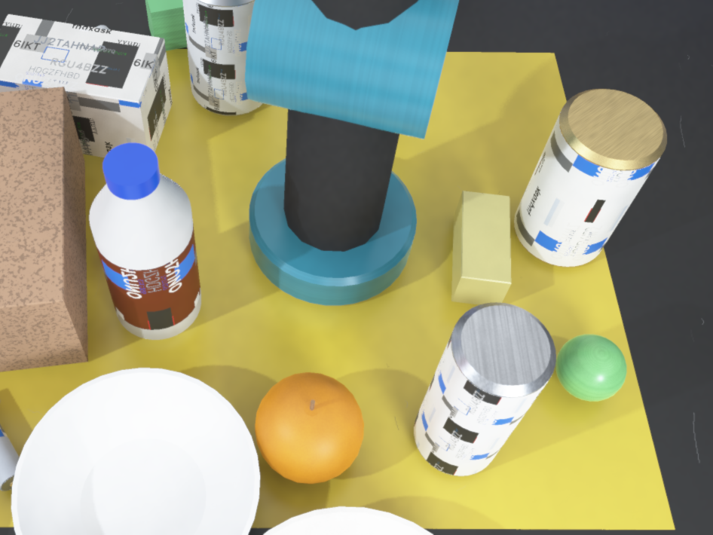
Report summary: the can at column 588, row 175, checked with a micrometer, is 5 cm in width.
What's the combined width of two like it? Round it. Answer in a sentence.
That would be 10 cm.

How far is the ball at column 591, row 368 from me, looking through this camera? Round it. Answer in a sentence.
The camera is 41 cm from the ball at column 591, row 368.

